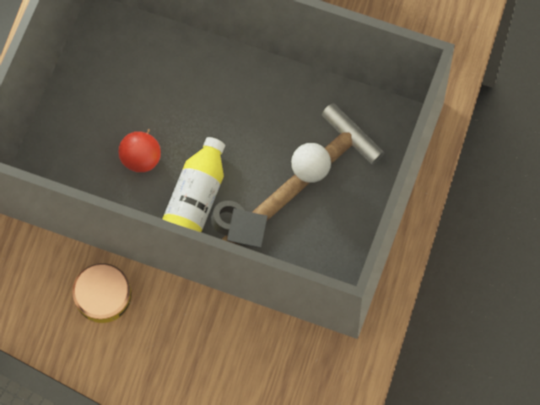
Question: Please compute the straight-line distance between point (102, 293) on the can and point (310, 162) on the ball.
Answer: Estimated: 0.36 m.

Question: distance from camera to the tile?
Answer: 2.7 m, roughly.

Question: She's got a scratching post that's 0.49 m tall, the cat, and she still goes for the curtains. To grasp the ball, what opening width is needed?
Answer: 0.06 m, roughly.

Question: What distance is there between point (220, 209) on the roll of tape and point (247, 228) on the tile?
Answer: Somewhere around 0.05 m.

